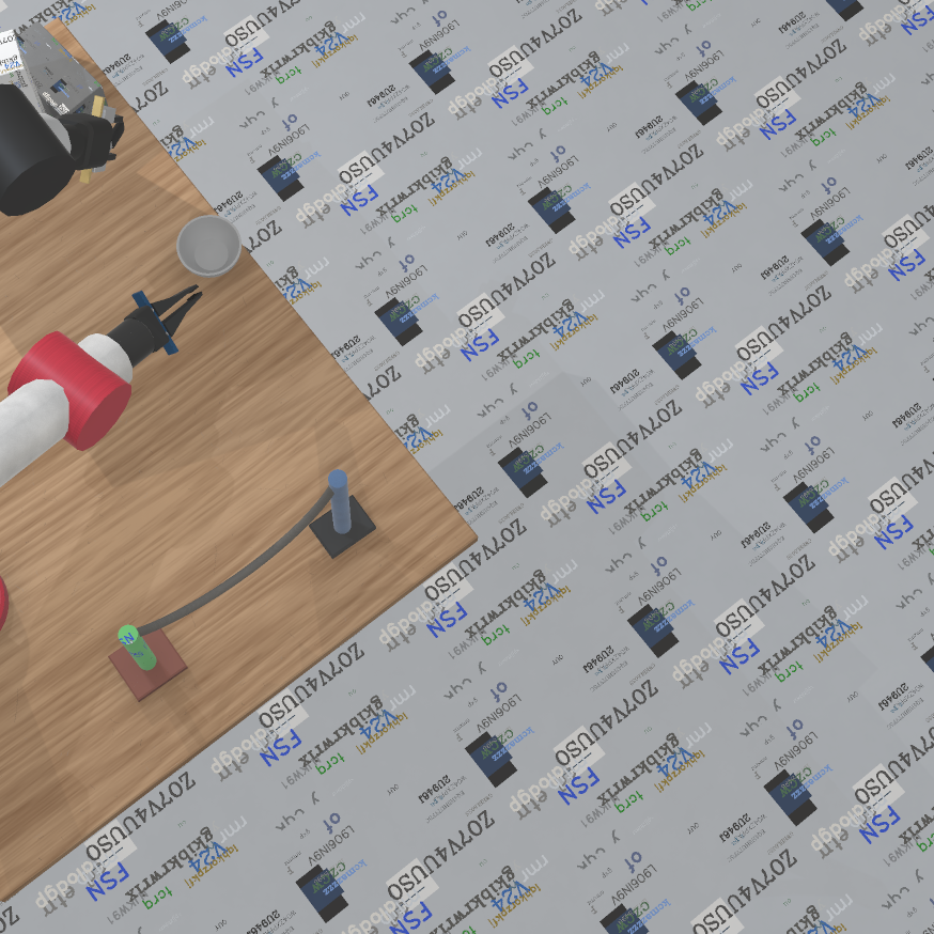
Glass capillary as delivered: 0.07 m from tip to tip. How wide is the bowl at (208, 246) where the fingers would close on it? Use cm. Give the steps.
Distance ≈ 247.1 cm
Edges: (176, 246), (240, 246)
Size in pixels = 240 − 176 = 64 px
Focal length ≈ 1890 px
Actual size = distance × size in pixels / focal length = 247.1 × 64 / 1890 = 8.4 cm
